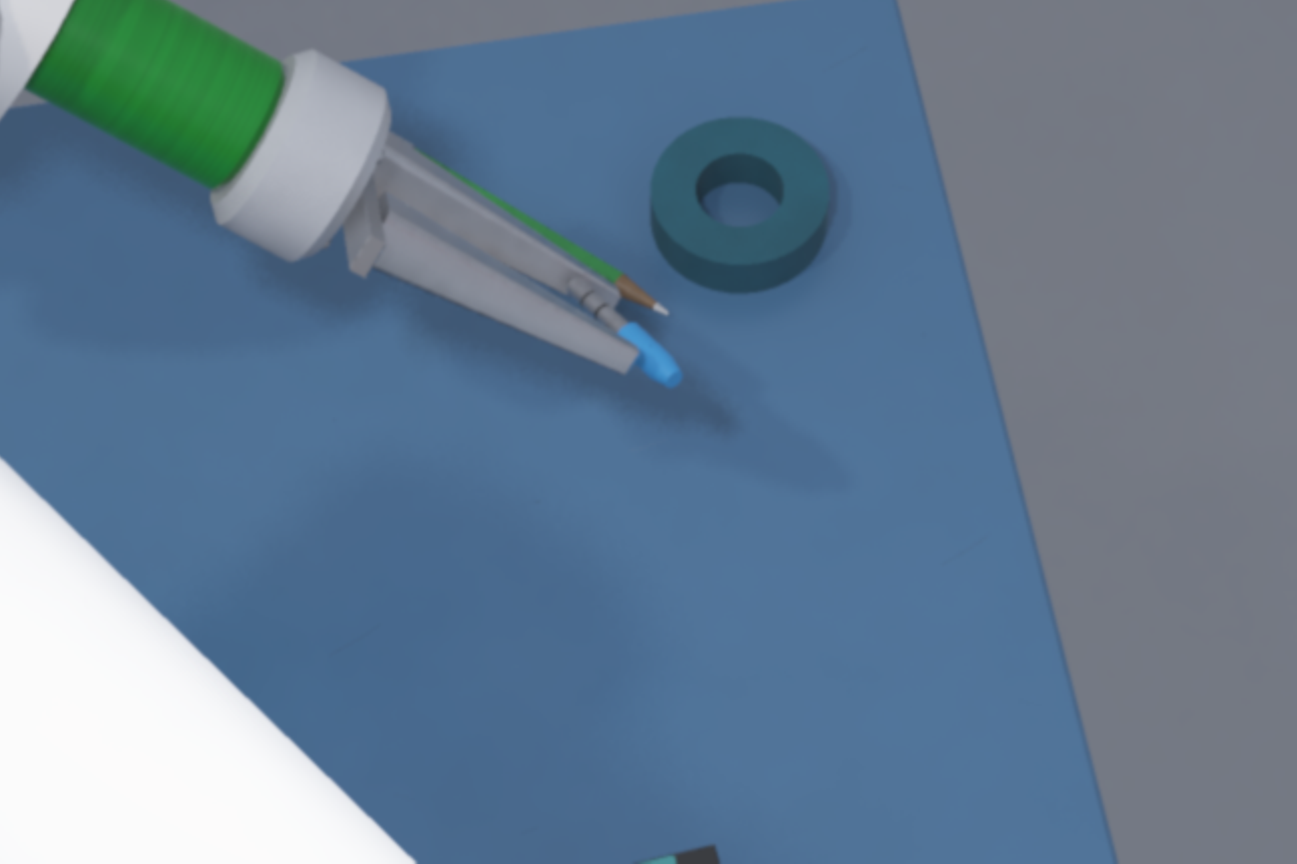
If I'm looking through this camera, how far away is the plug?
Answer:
4.2 feet.
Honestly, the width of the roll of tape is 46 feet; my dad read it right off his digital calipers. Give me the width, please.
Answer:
Roughly 0.2 feet. The 46 feet figure must have the wrong number or unit.
